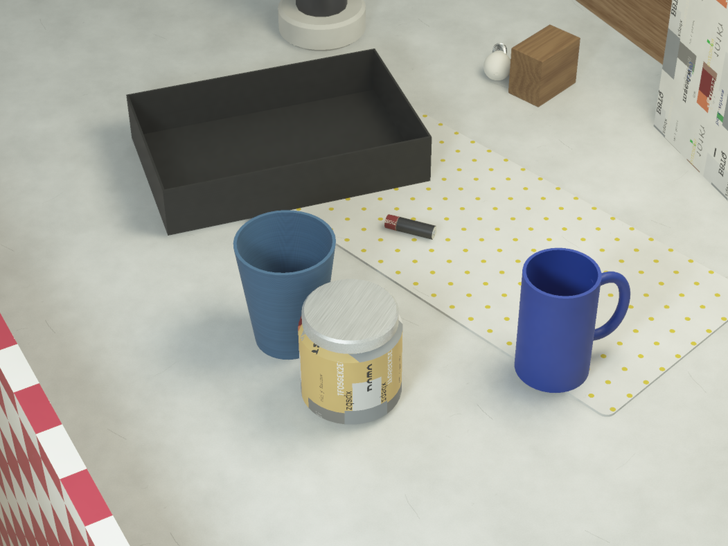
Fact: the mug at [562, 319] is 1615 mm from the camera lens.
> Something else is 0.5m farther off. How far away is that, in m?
2.115m
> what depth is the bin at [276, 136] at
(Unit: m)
2.073m
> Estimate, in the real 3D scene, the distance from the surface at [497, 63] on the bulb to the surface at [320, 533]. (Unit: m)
0.888m
